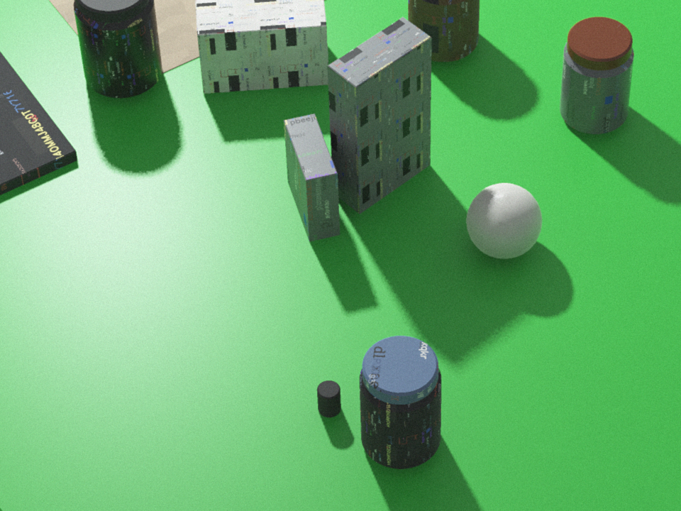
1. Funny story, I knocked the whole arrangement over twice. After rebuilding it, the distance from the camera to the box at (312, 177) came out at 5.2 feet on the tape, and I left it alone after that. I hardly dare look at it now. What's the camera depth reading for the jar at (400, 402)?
4.7 feet
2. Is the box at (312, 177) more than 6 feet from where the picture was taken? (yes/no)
no
